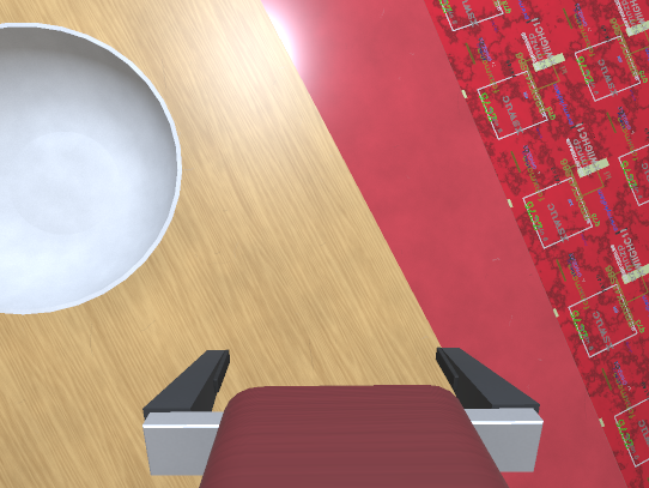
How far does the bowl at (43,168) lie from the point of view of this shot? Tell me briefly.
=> Roughly 11.4 inches from the viewpoint.
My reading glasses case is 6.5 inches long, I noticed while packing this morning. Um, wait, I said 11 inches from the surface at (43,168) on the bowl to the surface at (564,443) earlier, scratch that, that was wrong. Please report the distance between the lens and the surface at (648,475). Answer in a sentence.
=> The surface at (648,475) sits about 42.5 inches away.
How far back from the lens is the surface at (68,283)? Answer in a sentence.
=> Its depth is about 10.4 inches.
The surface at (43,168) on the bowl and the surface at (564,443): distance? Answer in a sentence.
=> I'd say 19.1 inches.
